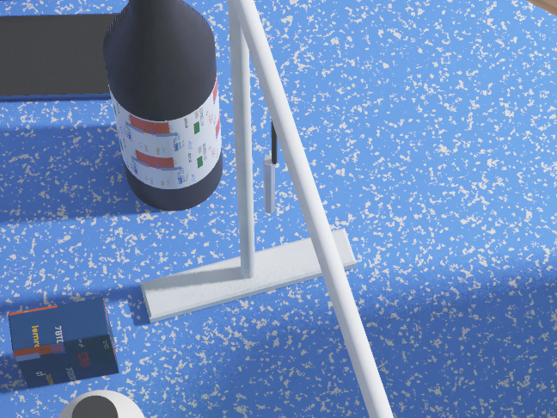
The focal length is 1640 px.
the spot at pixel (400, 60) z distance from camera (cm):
131.7
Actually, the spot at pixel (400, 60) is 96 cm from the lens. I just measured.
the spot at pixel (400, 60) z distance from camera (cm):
96
